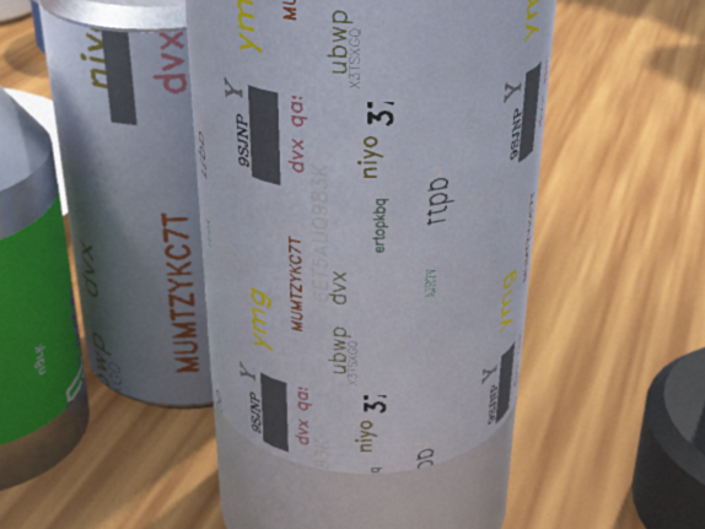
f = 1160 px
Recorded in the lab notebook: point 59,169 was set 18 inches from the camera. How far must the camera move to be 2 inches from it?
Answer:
16 inches
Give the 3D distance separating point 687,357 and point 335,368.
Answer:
4.5 inches
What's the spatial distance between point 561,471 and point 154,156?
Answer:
5.6 inches
